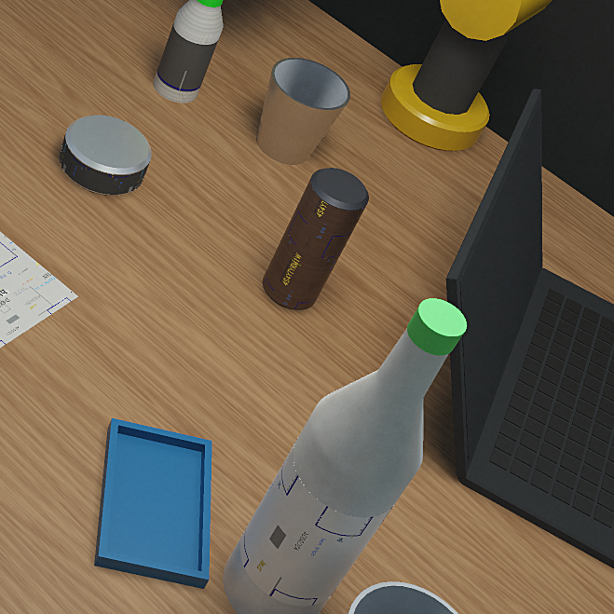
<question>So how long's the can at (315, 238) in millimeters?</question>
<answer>Roughly 139 mm.</answer>
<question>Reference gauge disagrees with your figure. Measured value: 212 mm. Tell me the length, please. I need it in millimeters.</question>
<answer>212 mm.</answer>
